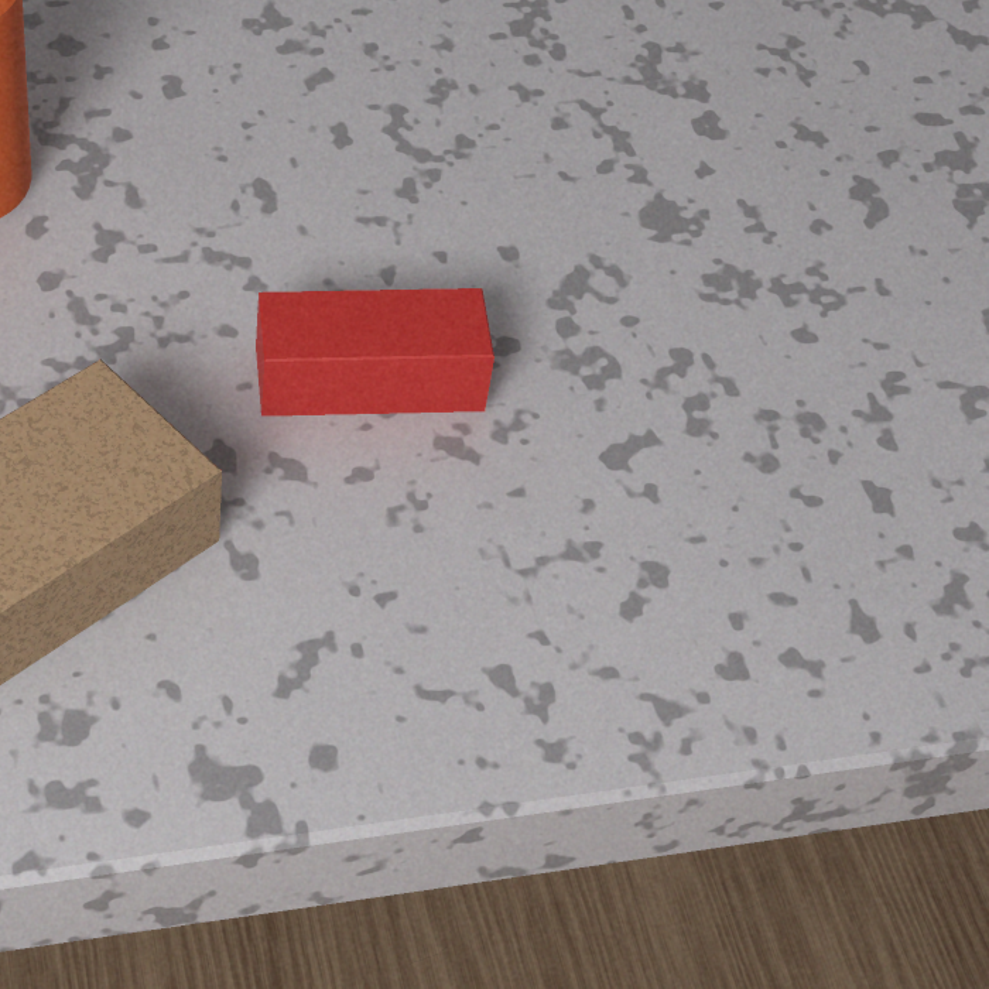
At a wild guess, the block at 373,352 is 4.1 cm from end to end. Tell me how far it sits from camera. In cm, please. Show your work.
True size ~ 5.5 cm
Edge pixels: (256, 354), (492, 349)
Apparent size = sqrt((492 - 256)**2 + (354 - 349)**2) = 236 px
Focal length ~ 2270 px
Depth = focal length * true size / apparent size = 2270 * 5.5 / 236 = 52.9 cm
